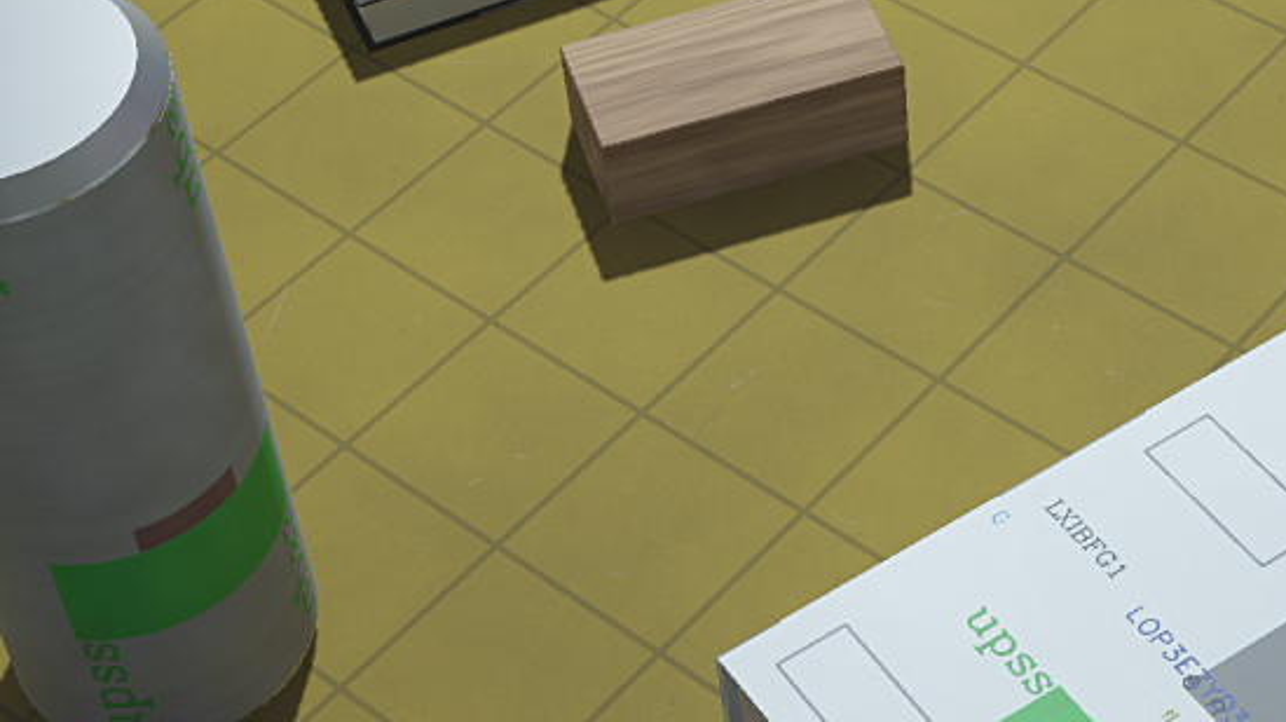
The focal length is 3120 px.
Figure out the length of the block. Along its longest axis, the block measures 2.5 inches.
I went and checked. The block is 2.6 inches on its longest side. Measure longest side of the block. The span of the block along its longest direction is 2.6 inches.
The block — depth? The block sits 24.4 inches from the camera.
